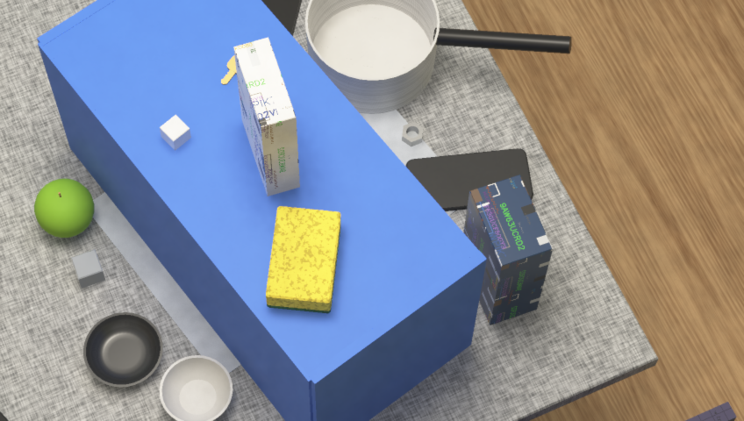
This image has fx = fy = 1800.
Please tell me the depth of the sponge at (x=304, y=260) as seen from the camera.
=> 1.92 meters
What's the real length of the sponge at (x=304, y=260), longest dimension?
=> 0.11 meters
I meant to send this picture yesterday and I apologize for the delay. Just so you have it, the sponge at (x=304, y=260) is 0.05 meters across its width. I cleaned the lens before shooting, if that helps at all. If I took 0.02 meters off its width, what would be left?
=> 0.03 meters
